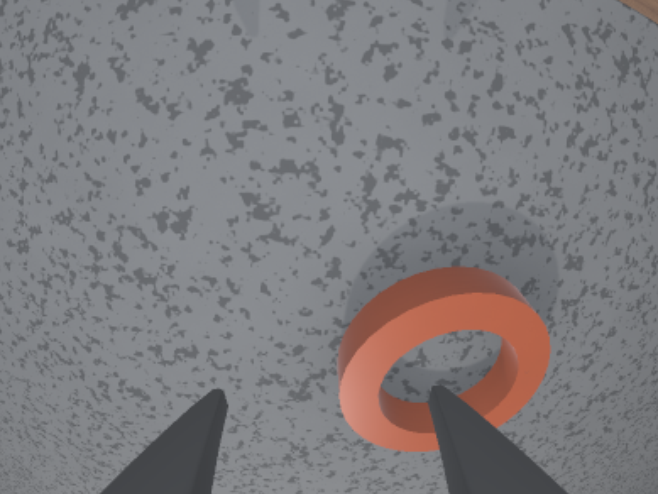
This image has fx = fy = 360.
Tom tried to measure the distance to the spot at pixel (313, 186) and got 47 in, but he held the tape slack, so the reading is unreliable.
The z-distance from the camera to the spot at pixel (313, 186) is 5.9 in.
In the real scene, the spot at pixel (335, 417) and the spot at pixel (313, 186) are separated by 5.6 in, point to point.
